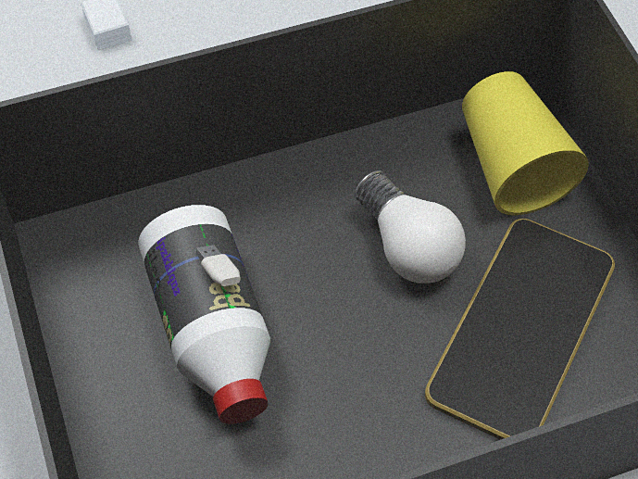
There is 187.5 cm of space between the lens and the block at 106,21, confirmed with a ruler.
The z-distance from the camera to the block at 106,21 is 187.5 cm.
